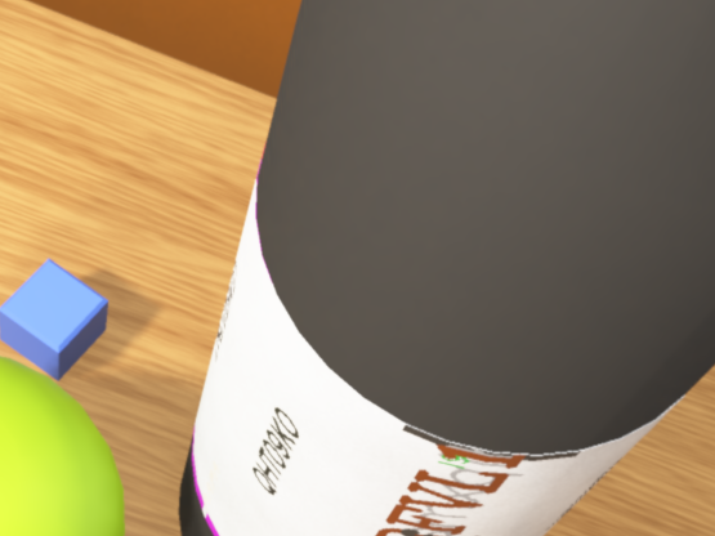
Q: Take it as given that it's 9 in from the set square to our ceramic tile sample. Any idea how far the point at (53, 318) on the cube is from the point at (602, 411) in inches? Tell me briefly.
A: Roughly 8 in.
